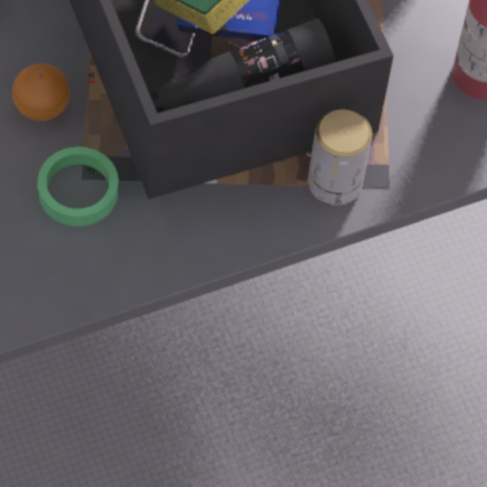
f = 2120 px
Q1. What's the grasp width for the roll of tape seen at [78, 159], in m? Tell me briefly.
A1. That'd be about 0.09 metres.

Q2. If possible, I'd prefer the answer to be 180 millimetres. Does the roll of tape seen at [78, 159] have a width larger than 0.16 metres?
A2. Nope

